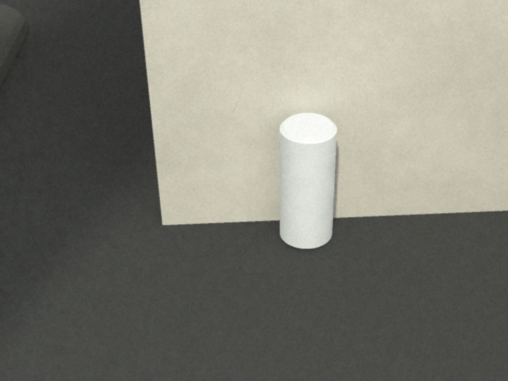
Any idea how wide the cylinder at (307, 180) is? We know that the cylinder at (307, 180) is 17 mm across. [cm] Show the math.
Real size = 1.7 cm (your figure)
So the width is 1.7 cm.
